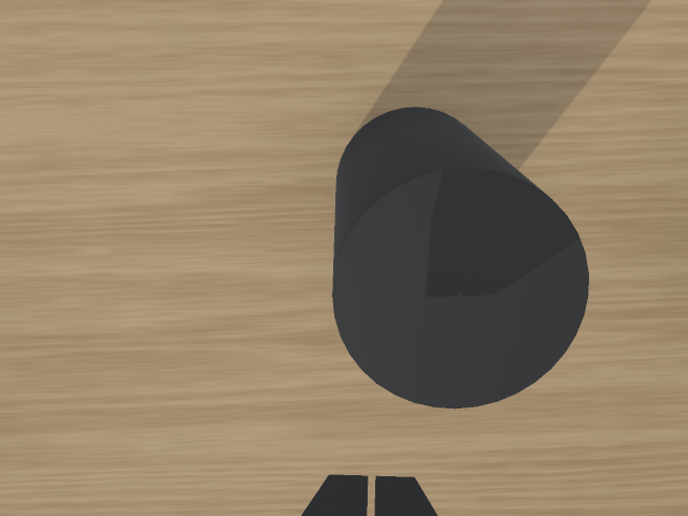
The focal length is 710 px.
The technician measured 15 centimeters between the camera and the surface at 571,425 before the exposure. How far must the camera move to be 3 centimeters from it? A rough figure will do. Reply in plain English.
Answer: It works out to 12 centimeters.
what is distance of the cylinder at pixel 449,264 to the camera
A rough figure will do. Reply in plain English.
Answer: The camera is 8 centimeters from the cylinder at pixel 449,264.
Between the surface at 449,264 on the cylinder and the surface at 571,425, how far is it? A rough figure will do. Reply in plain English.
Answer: Straight line: 9 centimeters.
